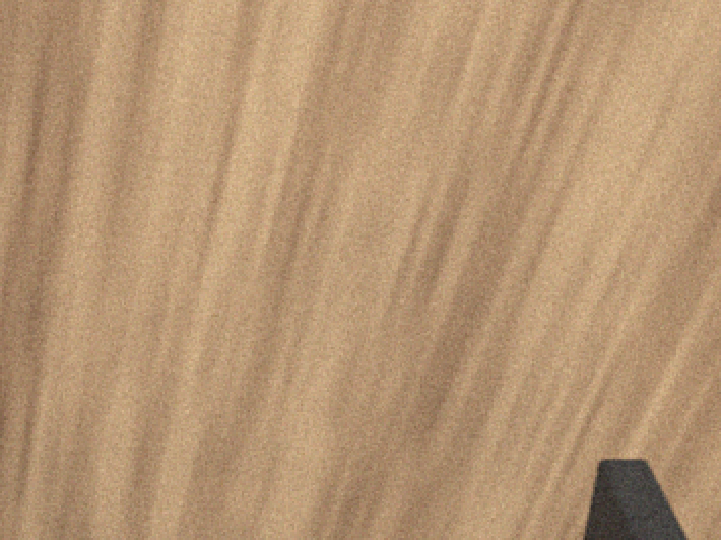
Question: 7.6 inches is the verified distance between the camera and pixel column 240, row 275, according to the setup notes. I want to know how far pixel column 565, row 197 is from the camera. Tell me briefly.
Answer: The depth is 7.3 inches.

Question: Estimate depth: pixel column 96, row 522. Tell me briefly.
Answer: The depth is 8.8 inches.

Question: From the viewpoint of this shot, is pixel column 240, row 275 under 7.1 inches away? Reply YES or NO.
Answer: NO.

